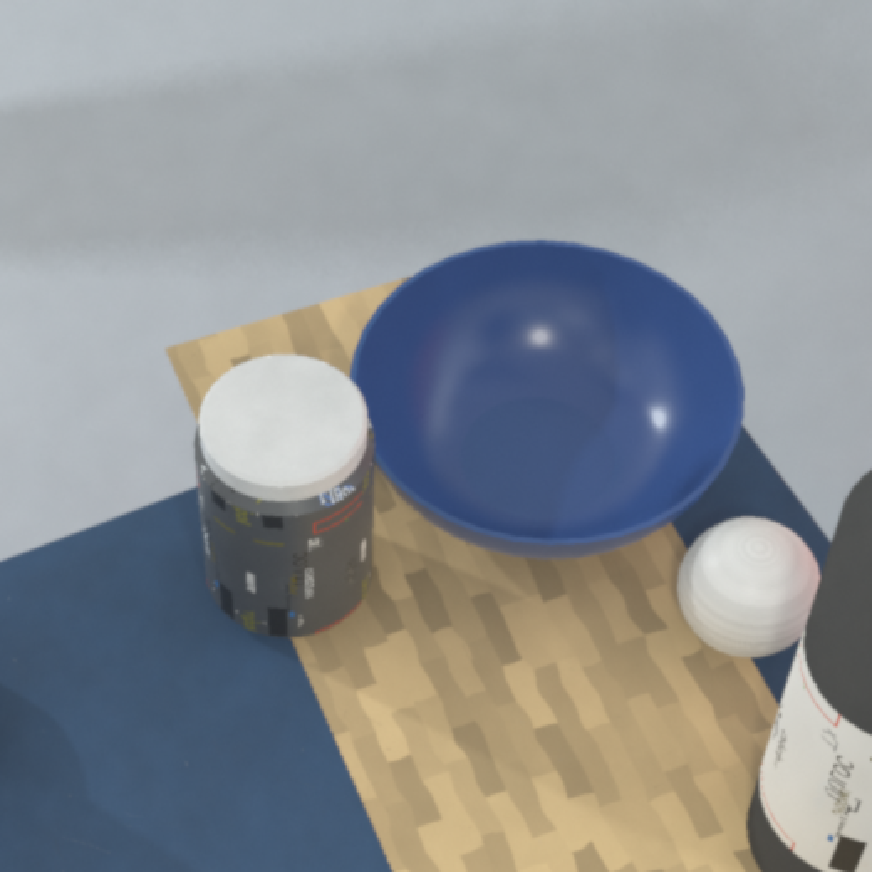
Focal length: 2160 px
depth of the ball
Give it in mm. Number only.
997
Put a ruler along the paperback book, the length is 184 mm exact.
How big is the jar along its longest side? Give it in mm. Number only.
142
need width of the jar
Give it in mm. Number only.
81
